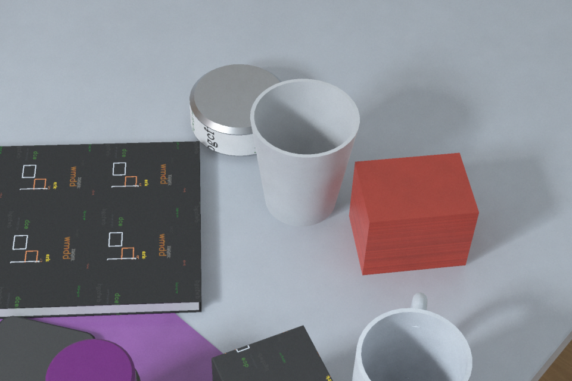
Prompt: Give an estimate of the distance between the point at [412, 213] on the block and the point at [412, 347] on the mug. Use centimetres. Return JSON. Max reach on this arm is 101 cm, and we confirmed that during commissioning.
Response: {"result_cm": 11.3}

